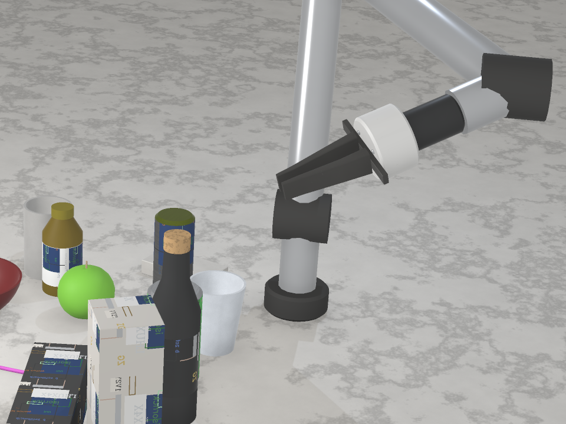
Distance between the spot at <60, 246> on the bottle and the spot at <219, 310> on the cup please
Approx. 0.27 m

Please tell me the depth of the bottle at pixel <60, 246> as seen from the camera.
Approx. 1.88 m

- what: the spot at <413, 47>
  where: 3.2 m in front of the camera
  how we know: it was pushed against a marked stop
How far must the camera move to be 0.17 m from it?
3.03 m

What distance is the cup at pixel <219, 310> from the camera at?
Approx. 1.78 m

